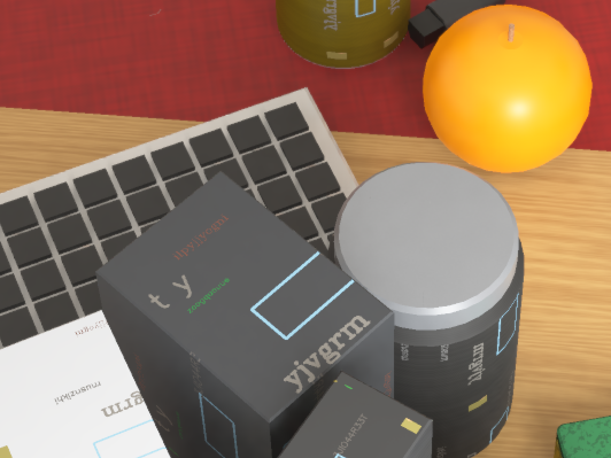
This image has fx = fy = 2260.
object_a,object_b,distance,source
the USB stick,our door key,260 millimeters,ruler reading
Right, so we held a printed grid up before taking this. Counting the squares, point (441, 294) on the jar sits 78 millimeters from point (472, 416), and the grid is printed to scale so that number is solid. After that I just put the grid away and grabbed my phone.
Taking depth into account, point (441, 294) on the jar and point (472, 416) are 78 millimeters apart.
